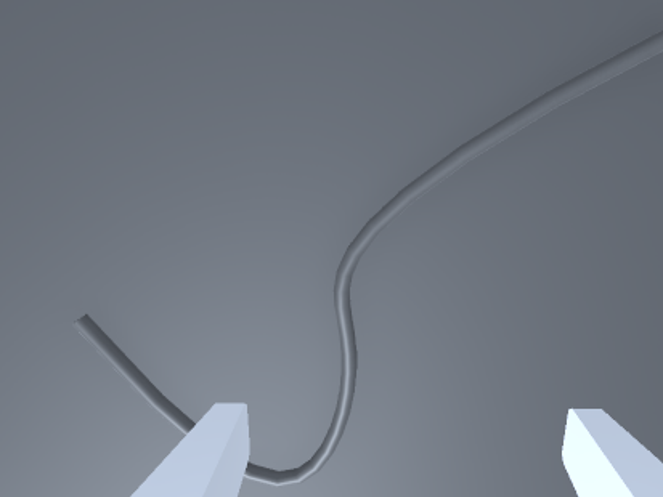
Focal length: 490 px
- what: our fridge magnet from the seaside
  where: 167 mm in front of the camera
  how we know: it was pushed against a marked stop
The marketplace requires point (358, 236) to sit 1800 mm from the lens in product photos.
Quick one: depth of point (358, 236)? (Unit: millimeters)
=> 178
